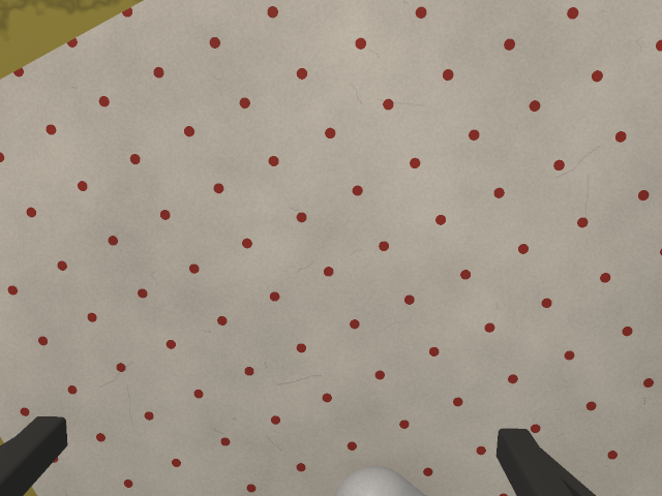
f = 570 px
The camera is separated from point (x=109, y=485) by 192 millimetres.
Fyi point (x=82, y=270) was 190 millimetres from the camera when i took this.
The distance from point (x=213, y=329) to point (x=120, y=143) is 68 millimetres.
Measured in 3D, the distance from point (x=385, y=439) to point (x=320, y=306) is 53 millimetres.
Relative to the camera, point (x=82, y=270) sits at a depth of 190 millimetres.
